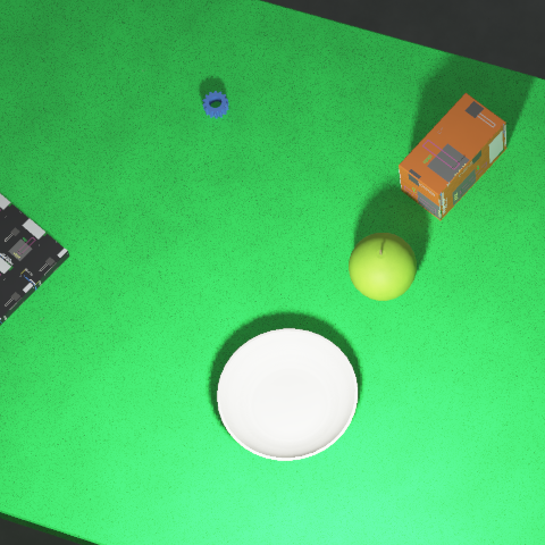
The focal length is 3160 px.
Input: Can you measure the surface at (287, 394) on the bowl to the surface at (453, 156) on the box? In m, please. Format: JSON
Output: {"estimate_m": 0.35}
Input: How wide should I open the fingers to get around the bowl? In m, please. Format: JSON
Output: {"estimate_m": 0.16}
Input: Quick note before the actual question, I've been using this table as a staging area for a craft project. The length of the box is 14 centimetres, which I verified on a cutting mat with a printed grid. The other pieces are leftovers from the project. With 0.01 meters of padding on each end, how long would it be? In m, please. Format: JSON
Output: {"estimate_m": 0.16}
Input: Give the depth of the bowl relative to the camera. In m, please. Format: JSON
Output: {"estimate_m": 3.74}
